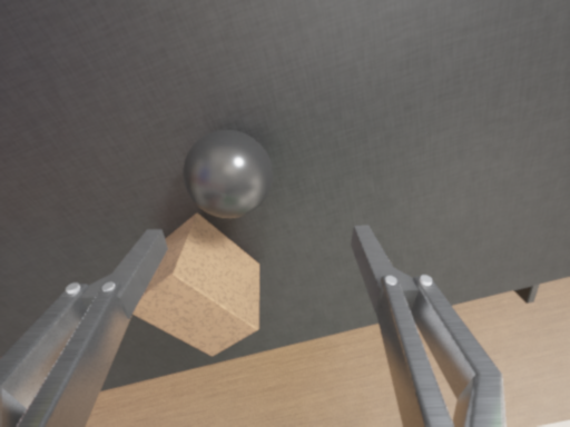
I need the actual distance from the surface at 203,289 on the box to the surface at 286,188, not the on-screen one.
~98 millimetres
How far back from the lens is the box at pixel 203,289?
~173 millimetres
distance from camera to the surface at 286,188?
~215 millimetres
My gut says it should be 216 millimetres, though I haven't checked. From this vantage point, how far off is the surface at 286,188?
~215 millimetres
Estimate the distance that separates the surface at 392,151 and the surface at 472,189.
~86 millimetres
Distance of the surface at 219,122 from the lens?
~184 millimetres
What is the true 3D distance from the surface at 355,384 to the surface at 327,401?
~354 millimetres
